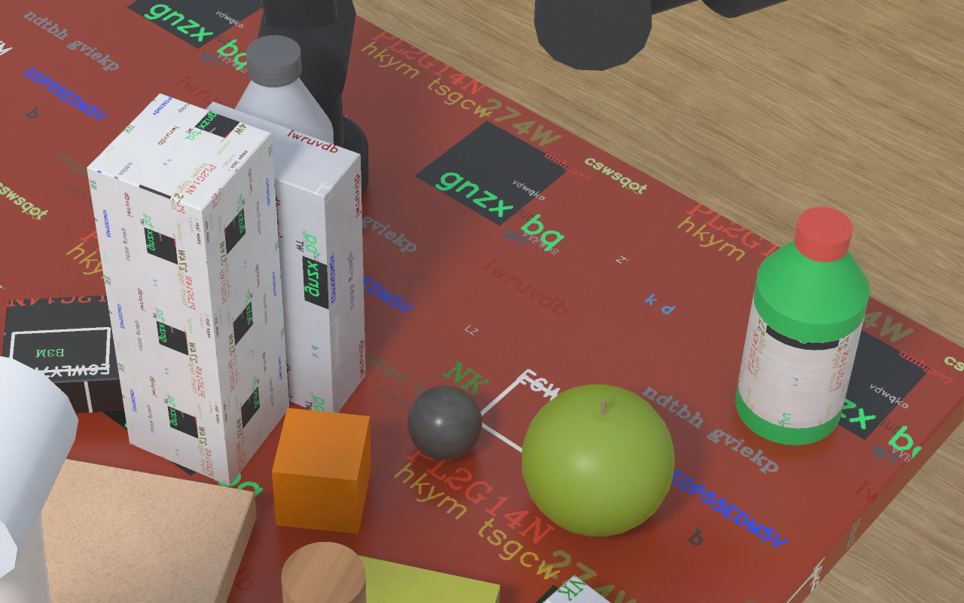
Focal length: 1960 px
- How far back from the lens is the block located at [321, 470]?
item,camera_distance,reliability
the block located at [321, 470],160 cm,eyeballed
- Somewhere near 106.3 cm.
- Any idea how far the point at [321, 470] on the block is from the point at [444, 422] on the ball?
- approx 8 cm
